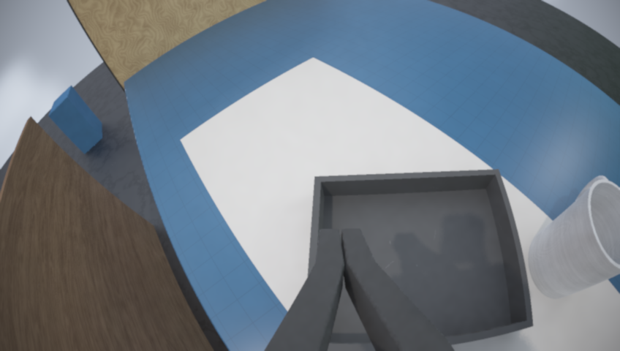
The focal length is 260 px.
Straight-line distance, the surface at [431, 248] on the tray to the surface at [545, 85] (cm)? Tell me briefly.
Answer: About 42.3 centimeters apart.
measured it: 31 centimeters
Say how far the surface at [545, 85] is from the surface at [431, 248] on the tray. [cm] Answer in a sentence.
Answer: It's 31 centimeters.
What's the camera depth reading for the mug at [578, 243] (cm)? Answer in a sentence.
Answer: The camera is 9.3 centimeters from the mug at [578, 243].
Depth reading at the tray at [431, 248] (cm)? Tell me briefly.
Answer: 17.1 centimeters.
